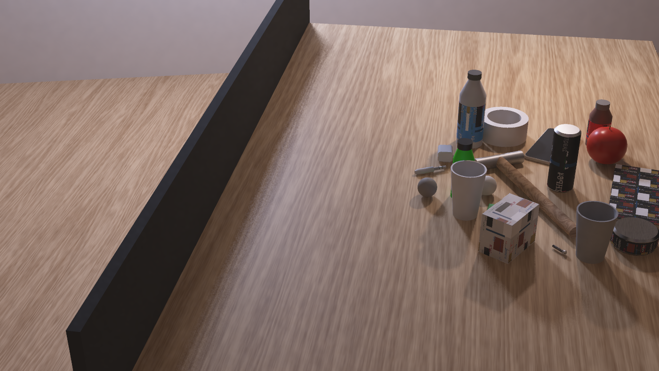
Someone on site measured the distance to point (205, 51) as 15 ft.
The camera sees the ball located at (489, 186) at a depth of 6 ft.
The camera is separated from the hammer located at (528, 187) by 6 ft.
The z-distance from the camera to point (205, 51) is 15 ft.
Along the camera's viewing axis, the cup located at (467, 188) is 6 ft out.
